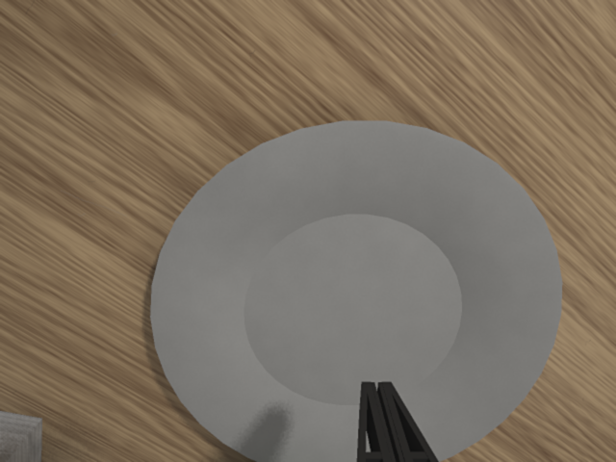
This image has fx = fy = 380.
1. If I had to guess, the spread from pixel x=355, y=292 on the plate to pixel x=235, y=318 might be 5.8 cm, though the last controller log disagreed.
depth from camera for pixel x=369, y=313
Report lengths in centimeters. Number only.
17.8
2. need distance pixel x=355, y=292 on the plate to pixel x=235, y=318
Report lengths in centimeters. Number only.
5.6
